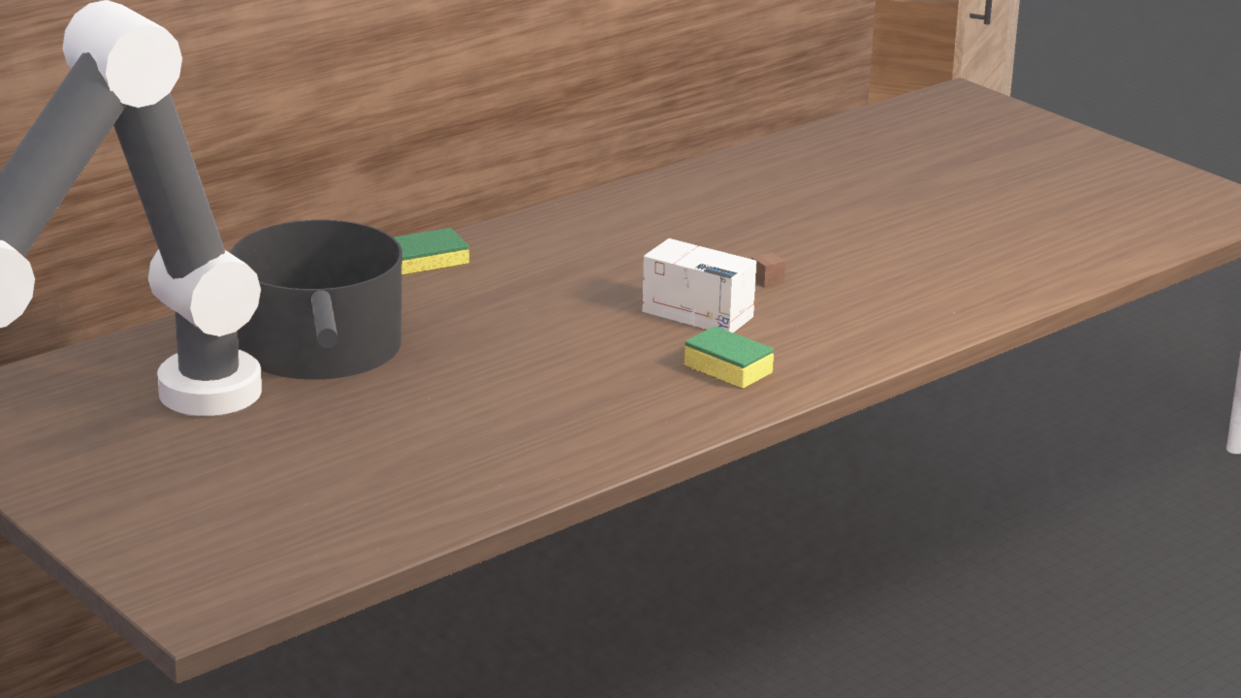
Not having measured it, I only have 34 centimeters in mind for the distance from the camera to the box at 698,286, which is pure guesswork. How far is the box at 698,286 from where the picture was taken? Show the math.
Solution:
True size ≈ 9.4 cm
Endpoints: (689, 324), (707, 248)
Size in pixels = √((707 − 689)² + (324 − 248)²) = 78 px
Focal length ≈ 2490 px
Distance from the camera = focal length × true size / size in pixels = 2490 × 9.4 / 78 = 300.1 cm
